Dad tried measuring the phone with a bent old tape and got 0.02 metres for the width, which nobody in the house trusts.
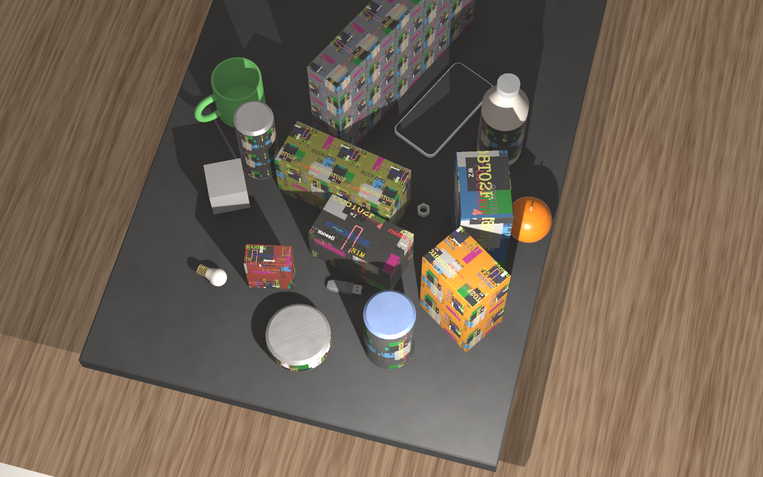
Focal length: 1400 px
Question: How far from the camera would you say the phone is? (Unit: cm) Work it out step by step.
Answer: Physical size ≈ 7.1 cm
Endpoints: (426, 93), (462, 126)
Size in the image = √((462 - 426)² + (126 - 93)²) = 49 px
Depth = focal length · physical size / size in the image = 1400 · 7.1 / 49 = 202.9 cm
